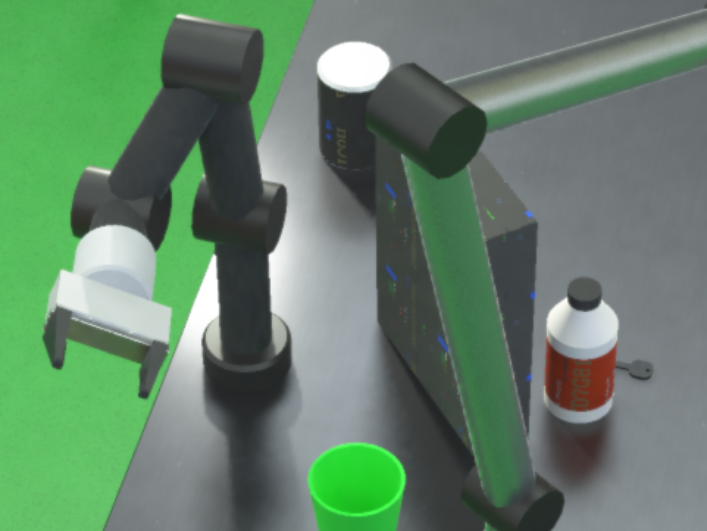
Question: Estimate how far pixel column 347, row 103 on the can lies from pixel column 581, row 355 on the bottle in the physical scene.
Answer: approx. 0.4 meters

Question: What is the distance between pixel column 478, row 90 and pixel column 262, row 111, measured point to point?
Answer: approx. 1.95 meters

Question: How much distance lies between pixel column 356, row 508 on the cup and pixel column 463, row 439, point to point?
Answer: approx. 0.14 meters

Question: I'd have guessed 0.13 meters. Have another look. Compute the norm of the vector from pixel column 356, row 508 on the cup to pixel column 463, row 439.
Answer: approx. 0.14 meters

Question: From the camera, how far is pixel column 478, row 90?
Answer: approx. 1.95 meters

